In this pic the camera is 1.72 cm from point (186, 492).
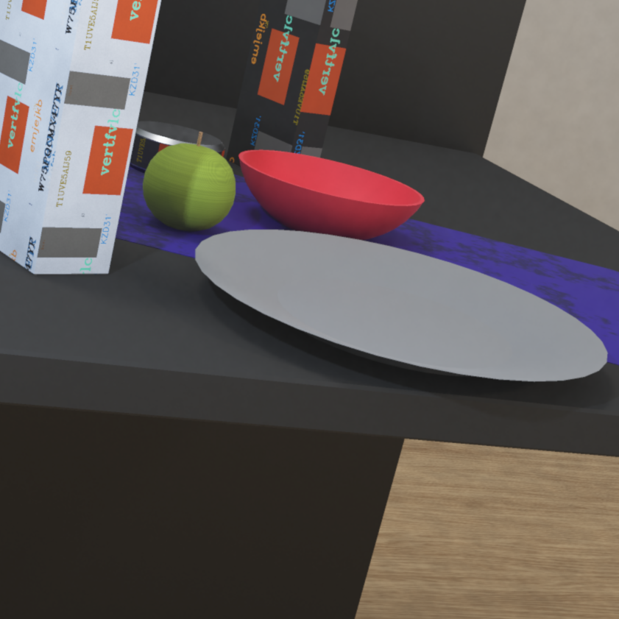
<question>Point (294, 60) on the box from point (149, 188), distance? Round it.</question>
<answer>0.3m</answer>
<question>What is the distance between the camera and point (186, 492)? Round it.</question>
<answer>About 1.72m, going by the photo. Is 1.72 cm a typo?</answer>
